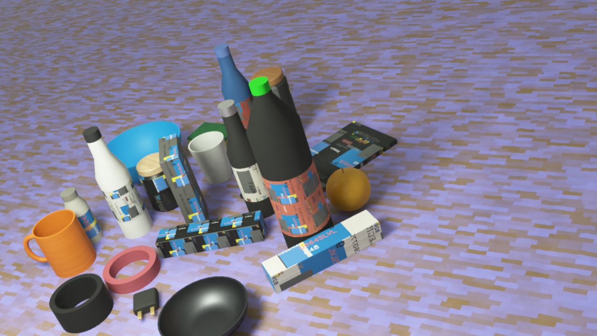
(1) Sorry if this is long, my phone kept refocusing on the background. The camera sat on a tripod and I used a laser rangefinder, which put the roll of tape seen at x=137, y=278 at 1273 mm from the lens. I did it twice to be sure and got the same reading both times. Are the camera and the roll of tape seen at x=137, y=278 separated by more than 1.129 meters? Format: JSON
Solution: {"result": true}
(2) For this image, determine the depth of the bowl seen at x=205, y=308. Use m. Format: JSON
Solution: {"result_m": 1.187}
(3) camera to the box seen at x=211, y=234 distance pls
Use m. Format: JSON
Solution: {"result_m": 1.301}
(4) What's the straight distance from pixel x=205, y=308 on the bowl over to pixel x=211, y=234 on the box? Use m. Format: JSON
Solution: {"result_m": 0.157}
